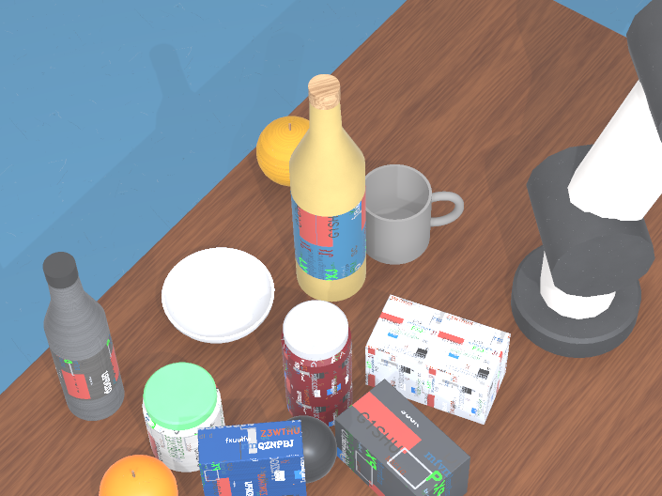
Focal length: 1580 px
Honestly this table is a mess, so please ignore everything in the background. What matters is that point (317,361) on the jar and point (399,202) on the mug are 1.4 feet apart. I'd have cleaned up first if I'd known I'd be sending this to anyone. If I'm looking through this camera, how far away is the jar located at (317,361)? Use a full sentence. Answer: The jar located at (317,361) has a depth from the camera of 6.7 feet.
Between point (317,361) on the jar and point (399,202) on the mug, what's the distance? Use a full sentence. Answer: Point (317,361) on the jar and point (399,202) on the mug are 1.4 feet apart.
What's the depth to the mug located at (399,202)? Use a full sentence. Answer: In camera coordinates, the mug located at (399,202) has a depth of 7.9 feet.
